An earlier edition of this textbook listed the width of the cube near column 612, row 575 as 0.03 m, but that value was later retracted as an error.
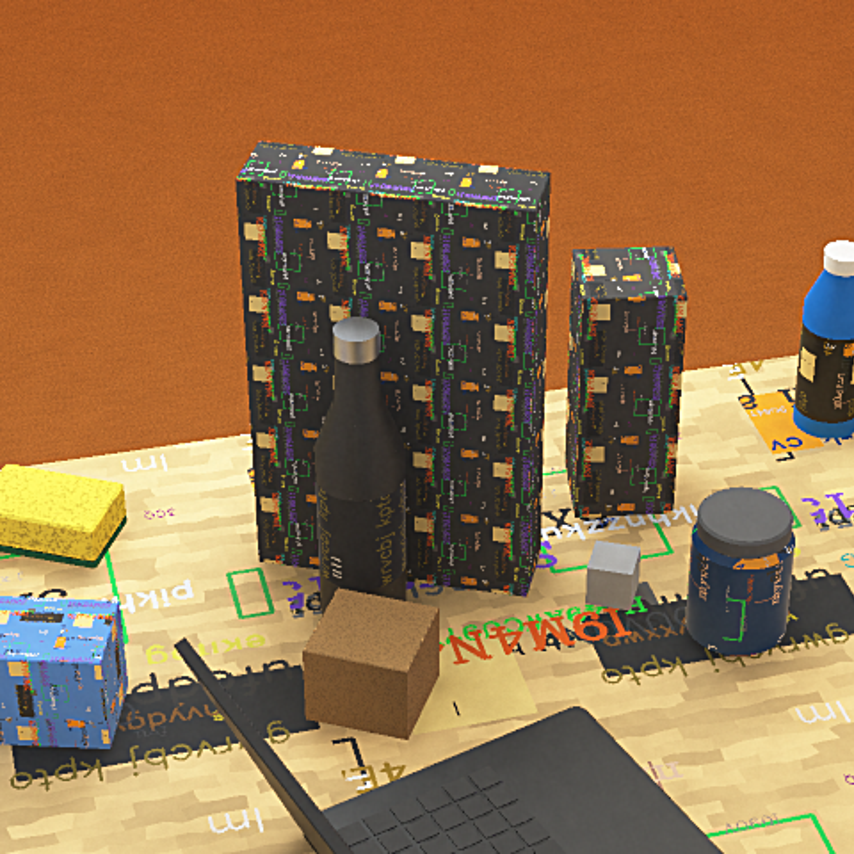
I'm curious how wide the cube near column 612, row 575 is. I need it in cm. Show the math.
Distance from the camera ≈ 163.1 cm
Edge pixels: (588, 572), (638, 579)
Size in the image = √((638 - 588)² + (579 - 572)²) = 50 px
Focal length ≈ 2340 px
True size = distance from the camera · size in the image / focal length = 163.1 · 50 / 2340 = 3.5 cm
